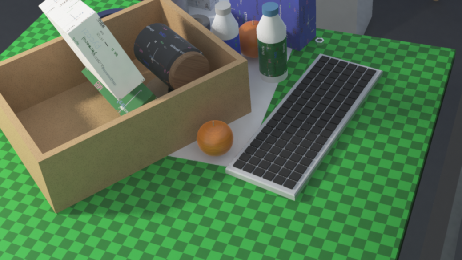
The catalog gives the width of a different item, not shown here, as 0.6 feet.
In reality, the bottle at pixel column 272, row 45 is 0.2 feet wide.
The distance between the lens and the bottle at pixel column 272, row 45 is 4.3 feet.
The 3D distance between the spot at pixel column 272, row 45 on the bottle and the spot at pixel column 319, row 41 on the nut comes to 0.6 feet.
